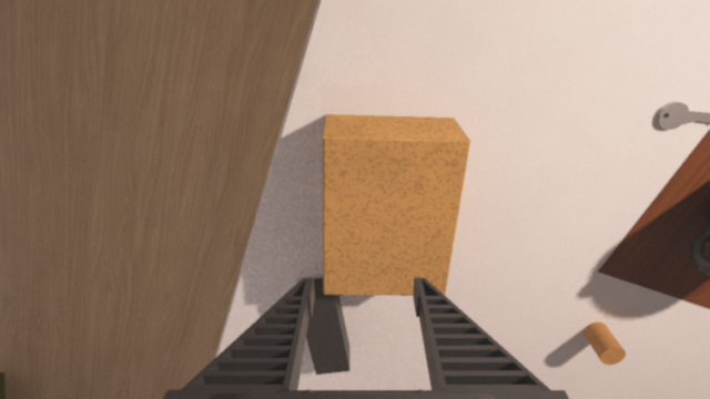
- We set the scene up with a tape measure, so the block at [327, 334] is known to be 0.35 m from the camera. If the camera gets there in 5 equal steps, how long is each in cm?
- 7 centimeters
